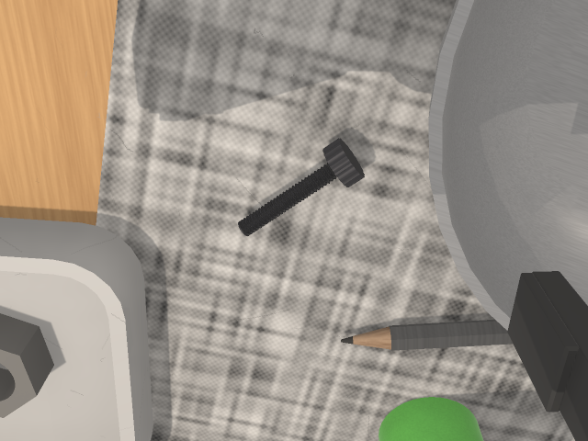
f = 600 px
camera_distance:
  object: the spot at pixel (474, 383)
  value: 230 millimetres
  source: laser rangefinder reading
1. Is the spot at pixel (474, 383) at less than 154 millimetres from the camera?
No
